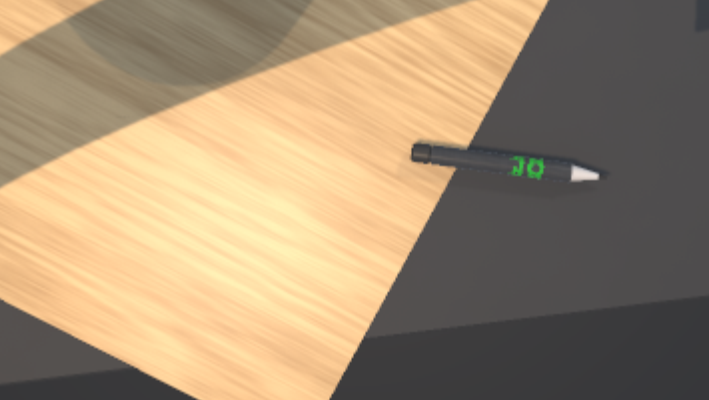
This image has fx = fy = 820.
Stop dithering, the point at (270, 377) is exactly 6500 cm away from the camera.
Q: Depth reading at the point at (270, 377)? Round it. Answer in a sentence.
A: I think there's been a mix-up: it looks like 41 cm, not 6500 cm.
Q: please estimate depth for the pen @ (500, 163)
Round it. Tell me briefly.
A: About 37 cm.
